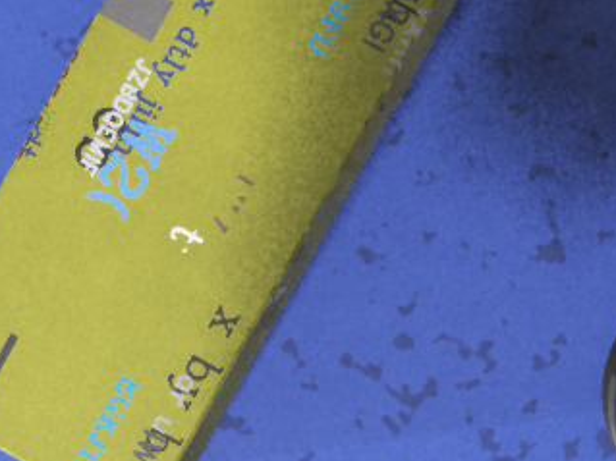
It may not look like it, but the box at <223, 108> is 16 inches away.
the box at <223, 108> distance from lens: 16 inches
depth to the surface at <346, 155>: 16 inches
